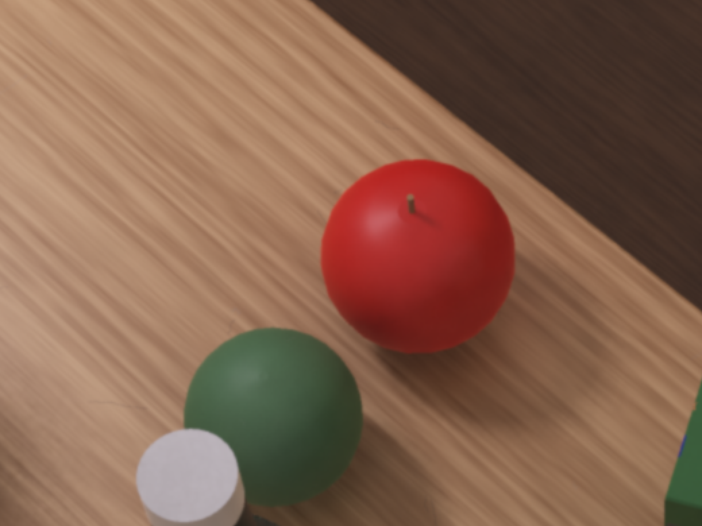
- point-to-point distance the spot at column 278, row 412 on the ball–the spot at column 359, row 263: 6.9cm
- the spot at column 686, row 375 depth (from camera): 111.4cm
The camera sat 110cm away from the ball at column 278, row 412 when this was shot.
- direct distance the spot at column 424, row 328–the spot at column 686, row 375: 11.2cm
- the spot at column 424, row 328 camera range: 113.7cm
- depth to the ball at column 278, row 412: 110cm
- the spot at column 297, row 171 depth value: 122.9cm
